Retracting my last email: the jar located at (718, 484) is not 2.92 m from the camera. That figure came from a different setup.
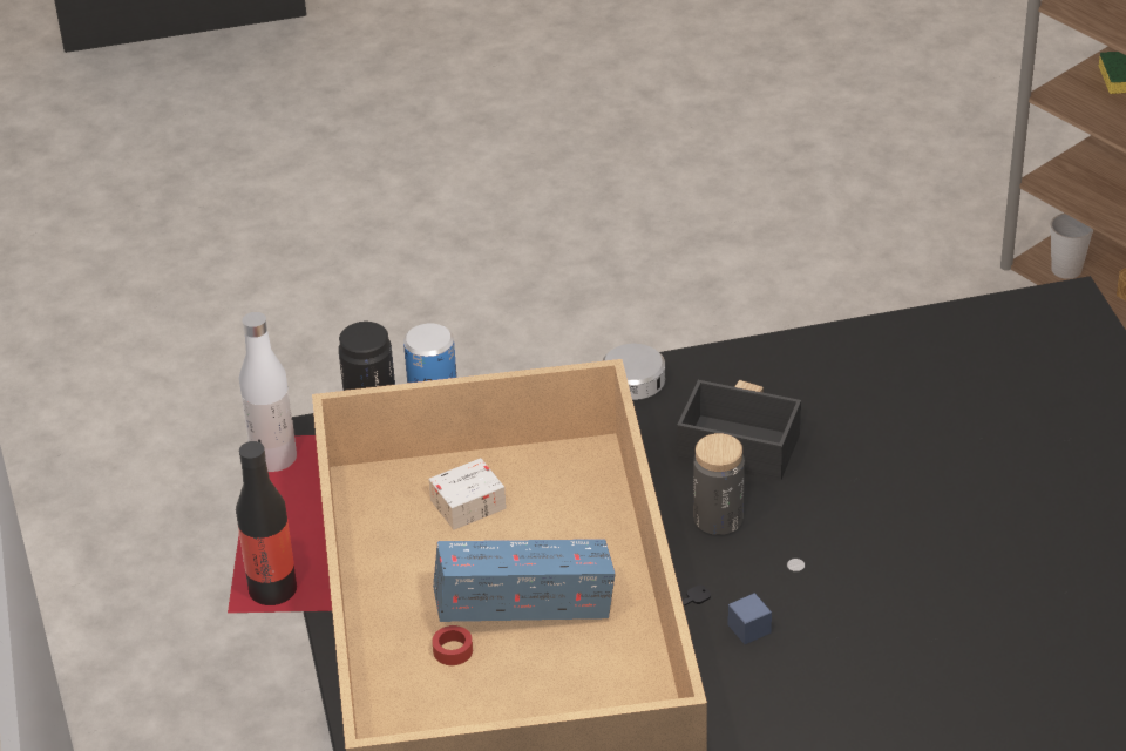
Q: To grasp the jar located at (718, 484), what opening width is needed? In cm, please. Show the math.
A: Distance from the camera: about 306.0 cm
Opposite edges: (693, 484), (743, 484)
Apparent size = 743 - 693 = 50 px
Focal length: about 2480 px
Physical size = distance from the camera * apparent size / focal length = 306.0 * 50 / 2480 = 6.2 cm
